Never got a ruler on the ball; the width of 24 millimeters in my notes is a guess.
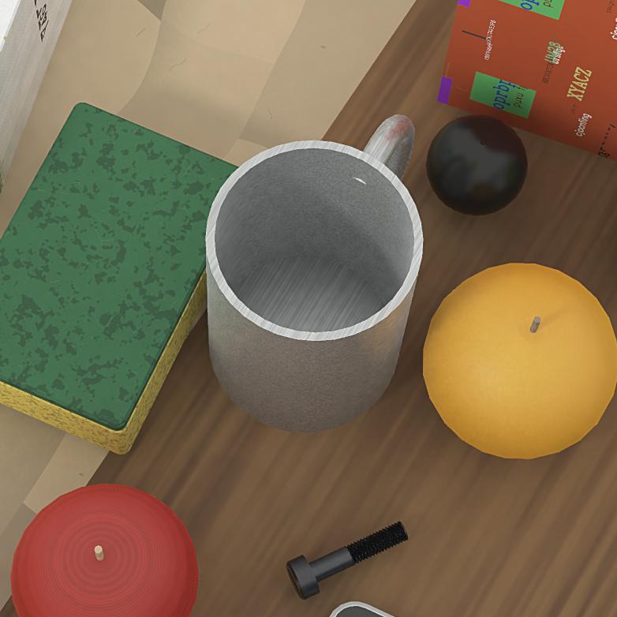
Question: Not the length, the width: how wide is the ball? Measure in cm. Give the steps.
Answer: Distance: about 75.8 cm
Endpoints: (441, 200), (512, 129)
Size in pixels = sqrt((512 - 441)^2 + (200 - 129)^2) = 100 px
Focal length: about 1960 px
True size = distance * size in pixels / focal length = 75.8 * 100 / 1960 = 3.9 cm
